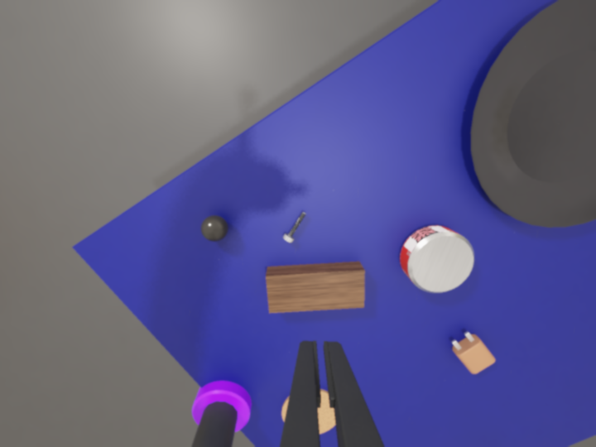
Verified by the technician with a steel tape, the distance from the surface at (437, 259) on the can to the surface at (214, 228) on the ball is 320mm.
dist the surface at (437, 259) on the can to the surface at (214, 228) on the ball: 320mm
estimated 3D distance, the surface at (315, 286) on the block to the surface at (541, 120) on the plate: 392mm
